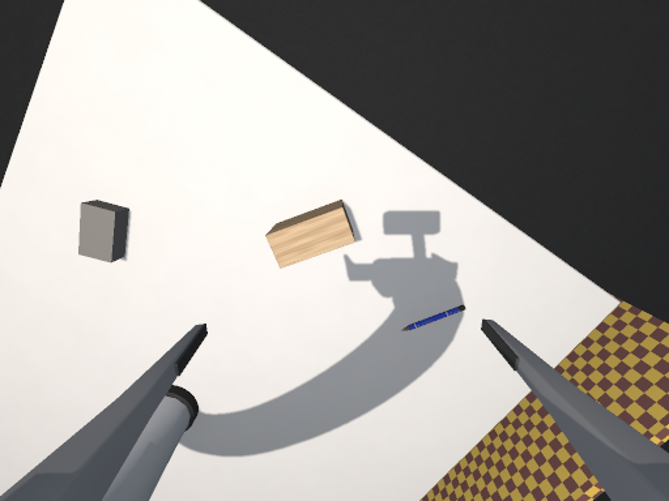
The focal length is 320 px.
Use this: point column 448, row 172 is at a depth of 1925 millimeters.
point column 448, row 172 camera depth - 1925 millimeters.
